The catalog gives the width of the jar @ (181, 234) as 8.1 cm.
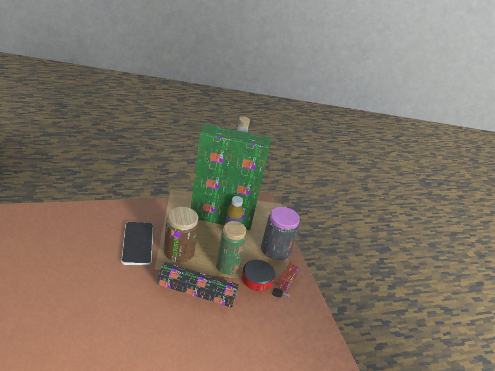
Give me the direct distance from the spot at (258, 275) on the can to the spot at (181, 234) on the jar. Approx. 22.5 cm.
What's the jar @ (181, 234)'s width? 8.1 cm.
